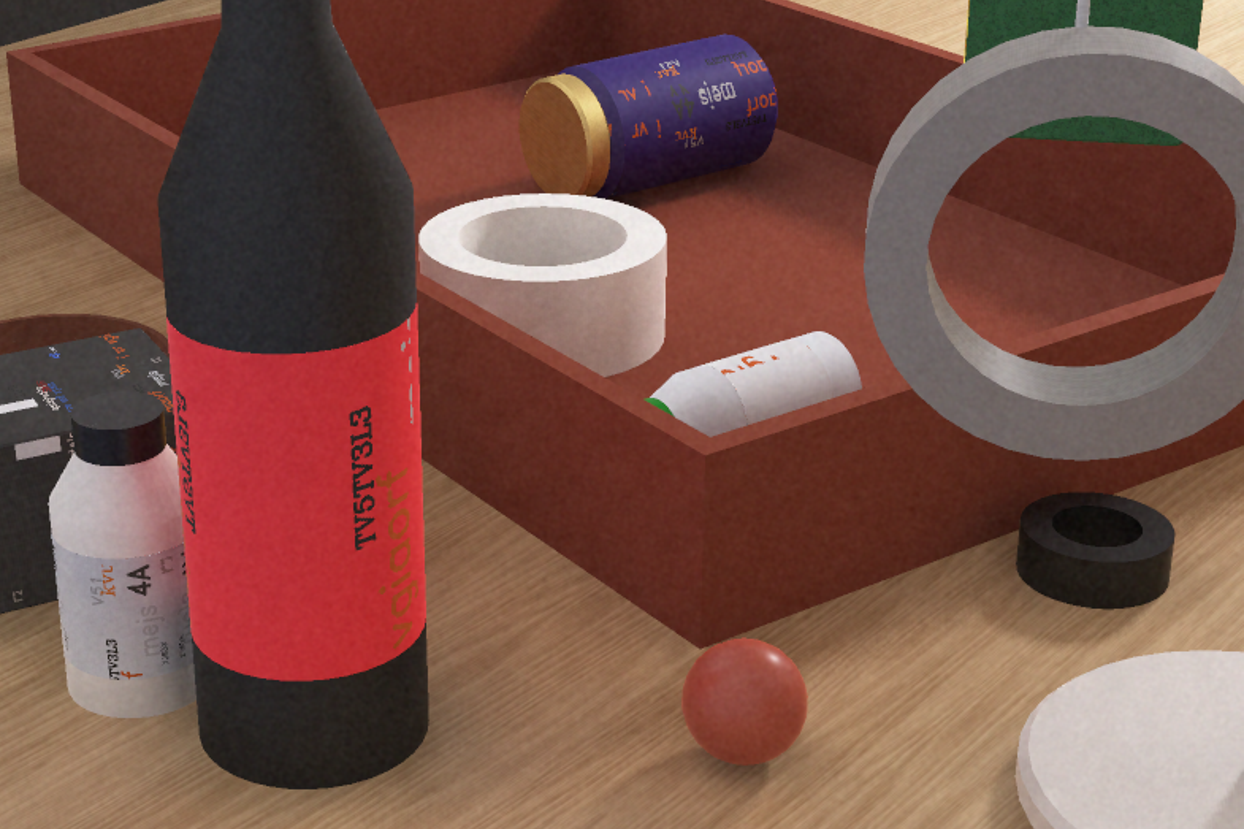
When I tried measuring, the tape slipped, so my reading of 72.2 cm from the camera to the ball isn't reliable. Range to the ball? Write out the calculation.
Real size ≈ 3.9 cm
Edges: (682, 702), (807, 702)
Size in the image = 807 − 682 = 125 px
Focal length ≈ 2280 px
Distance from the camera = focal length × real size / size in the image = 2280 × 3.9 / 125 = 71.1 cm
